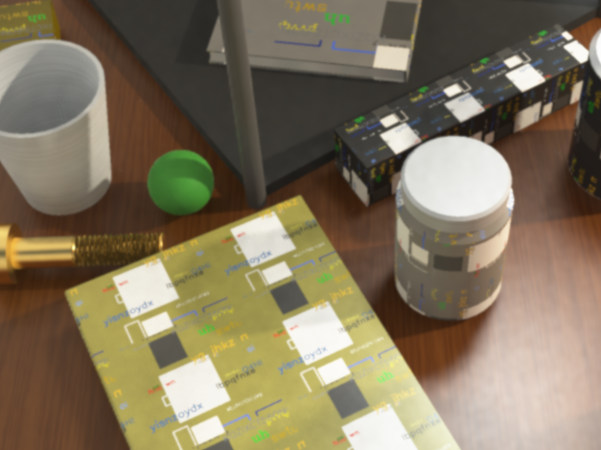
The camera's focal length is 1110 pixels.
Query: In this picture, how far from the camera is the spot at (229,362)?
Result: 63.7 centimetres
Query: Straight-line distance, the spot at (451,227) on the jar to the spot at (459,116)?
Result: 14.6 centimetres
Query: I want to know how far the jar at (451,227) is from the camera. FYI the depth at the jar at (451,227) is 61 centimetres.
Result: 61 centimetres
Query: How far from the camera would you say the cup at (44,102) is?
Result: 75.7 centimetres
